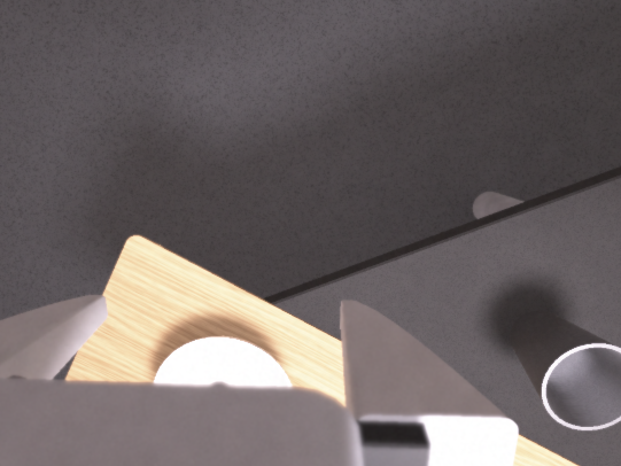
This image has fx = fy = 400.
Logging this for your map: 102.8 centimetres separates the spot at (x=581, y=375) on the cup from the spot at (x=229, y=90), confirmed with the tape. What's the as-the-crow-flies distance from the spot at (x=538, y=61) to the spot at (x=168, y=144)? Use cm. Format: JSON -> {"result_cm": 103.7}
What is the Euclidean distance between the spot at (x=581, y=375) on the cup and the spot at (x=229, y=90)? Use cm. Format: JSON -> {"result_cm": 102.8}
